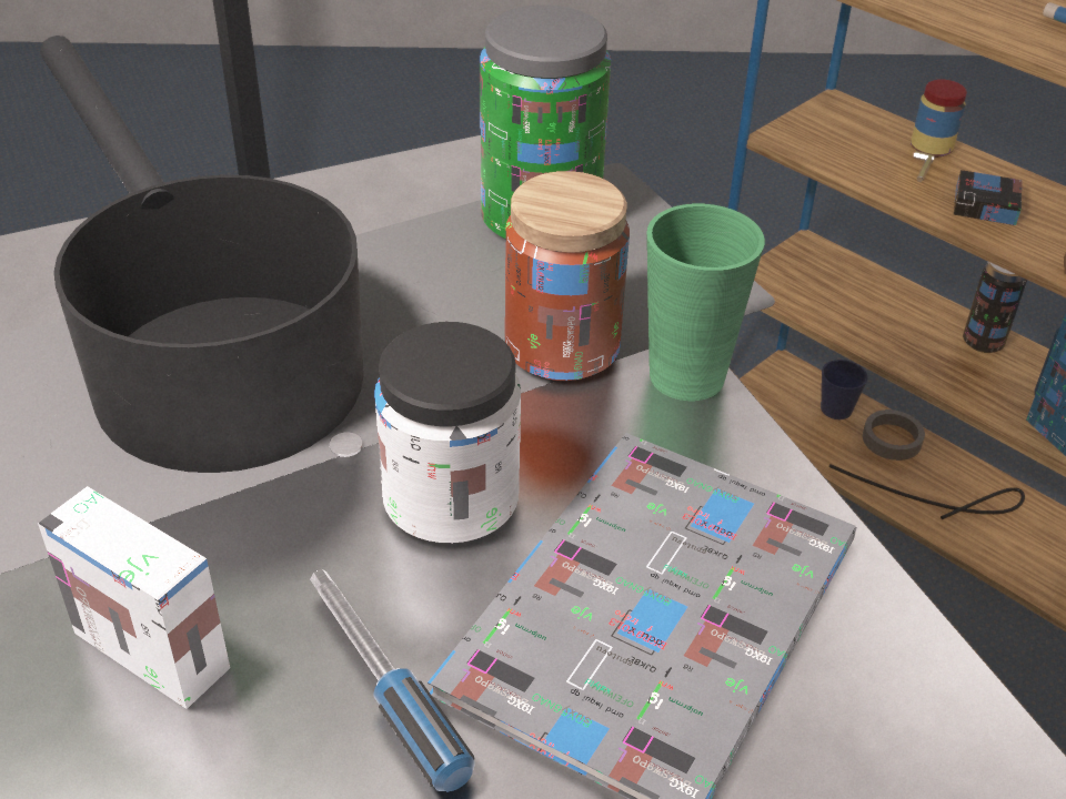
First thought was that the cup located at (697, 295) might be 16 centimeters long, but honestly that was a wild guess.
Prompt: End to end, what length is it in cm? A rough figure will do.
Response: around 12 centimeters

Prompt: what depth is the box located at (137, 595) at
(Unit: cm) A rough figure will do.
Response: It's about 58 centimeters away.

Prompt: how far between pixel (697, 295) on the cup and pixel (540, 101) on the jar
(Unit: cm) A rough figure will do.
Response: Roughly 19 centimeters.

